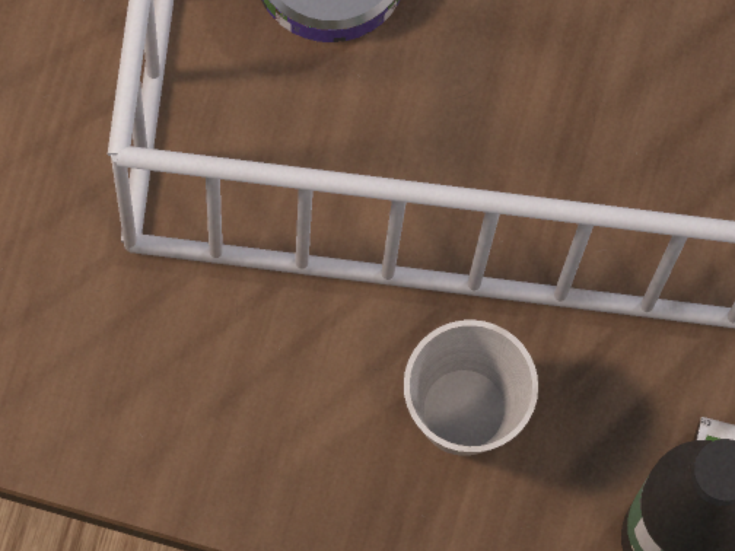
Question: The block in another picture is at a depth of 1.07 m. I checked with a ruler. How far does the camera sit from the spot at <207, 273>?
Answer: The camera sees the spot at <207, 273> at a depth of 2.21 m.

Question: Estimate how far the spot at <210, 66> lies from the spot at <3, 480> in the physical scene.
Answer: Straight-line distance, the spot at <3, 480> to the spot at <210, 66>: 0.26 m.

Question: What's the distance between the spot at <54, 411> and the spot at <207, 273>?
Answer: The vector from the spot at <54, 411> to the spot at <207, 273> has a length of 0.11 m.

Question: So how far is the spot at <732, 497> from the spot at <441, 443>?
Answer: The vector from the spot at <732, 497> to the spot at <441, 443> has a length of 0.21 m.

